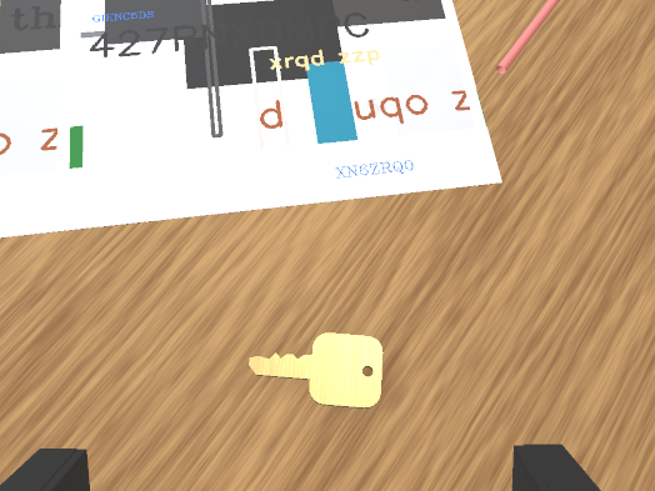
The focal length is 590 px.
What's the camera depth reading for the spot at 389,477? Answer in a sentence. The camera is 20.6 cm from the spot at 389,477.
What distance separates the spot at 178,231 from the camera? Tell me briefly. Roughly 23.7 cm.
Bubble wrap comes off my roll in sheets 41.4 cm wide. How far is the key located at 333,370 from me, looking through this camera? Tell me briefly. About 21.5 cm.
